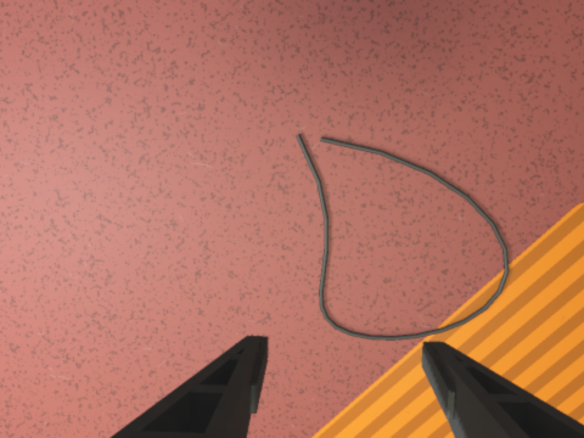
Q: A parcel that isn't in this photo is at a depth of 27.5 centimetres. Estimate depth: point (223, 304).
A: about 41.5 centimetres
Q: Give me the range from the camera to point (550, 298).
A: about 38.8 centimetres
